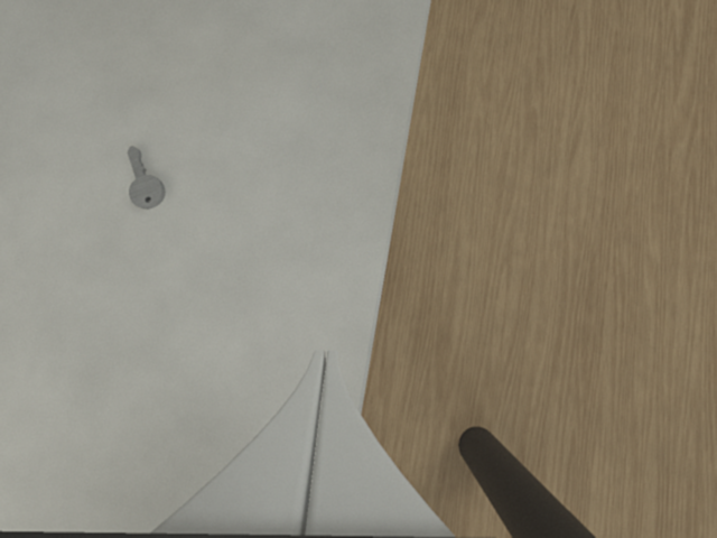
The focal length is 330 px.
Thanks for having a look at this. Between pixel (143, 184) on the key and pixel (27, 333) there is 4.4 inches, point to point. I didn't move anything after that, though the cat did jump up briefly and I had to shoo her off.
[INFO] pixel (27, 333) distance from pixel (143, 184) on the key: 4.4 inches
